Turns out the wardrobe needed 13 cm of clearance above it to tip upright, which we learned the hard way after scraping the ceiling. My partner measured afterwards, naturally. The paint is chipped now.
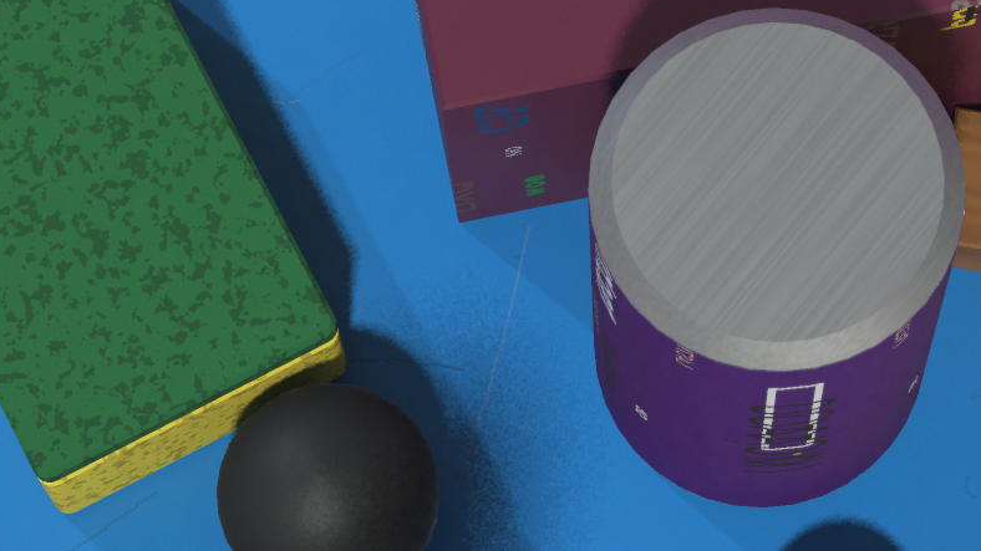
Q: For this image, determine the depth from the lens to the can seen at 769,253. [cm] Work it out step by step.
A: Physical span ≈ 6.3 cm
Edges: (589, 213), (941, 300)
Span in pixels = √((941 - 589)² + (300 - 213)²) = 363 px
Focal length ≈ 4280 px
Distance = focal length · physical span / span in pixels = 4280 · 6.3 / 363 = 74.3 cm
